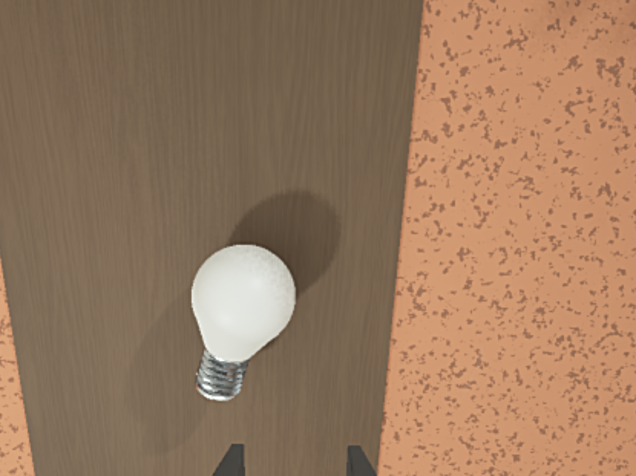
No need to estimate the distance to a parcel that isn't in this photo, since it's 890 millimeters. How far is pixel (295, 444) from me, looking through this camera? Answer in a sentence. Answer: The depth is 346 millimeters.
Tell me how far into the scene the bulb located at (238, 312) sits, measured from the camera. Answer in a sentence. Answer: It's 263 millimeters away.
